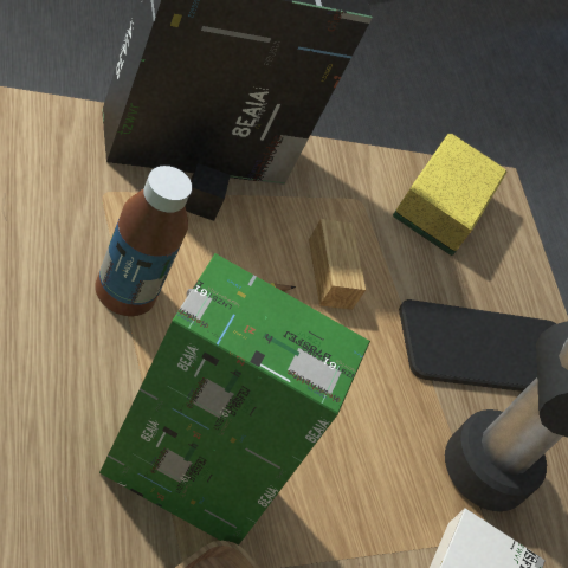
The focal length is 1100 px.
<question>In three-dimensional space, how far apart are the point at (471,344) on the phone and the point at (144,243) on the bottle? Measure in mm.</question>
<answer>about 306 millimeters</answer>
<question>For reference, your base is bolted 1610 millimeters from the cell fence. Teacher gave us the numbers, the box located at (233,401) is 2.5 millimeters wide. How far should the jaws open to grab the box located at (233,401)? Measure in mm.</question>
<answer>It looks closer to 103 millimeters, so I'd double-check that 2.5 millimeters.</answer>
